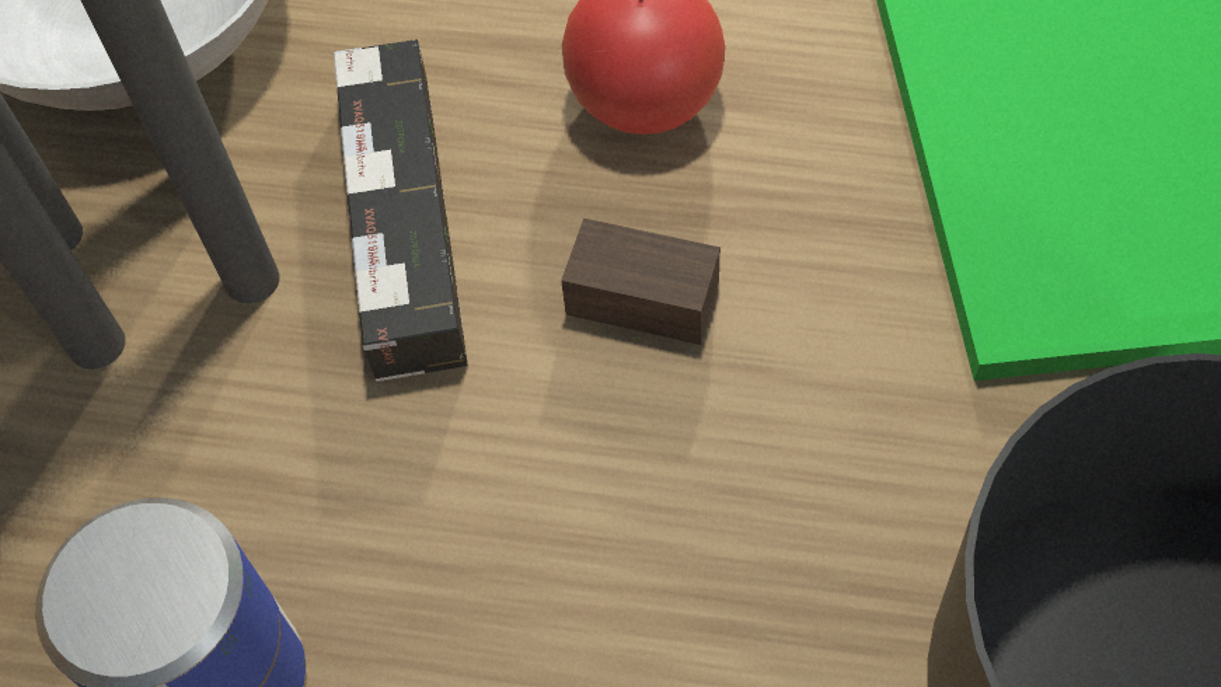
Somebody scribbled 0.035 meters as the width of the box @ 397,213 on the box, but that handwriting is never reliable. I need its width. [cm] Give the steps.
Distance from the camera ≈ 69.7 cm
Edge pixels: (350, 217), (443, 203)
Apparent size = √((443 - 350)² + (217 - 203)²) = 94 px
Focal length ≈ 1450 px
Physical size = distance from the camera · apparent size / focal length = 69.7 · 94 / 1450 = 4.5 cm
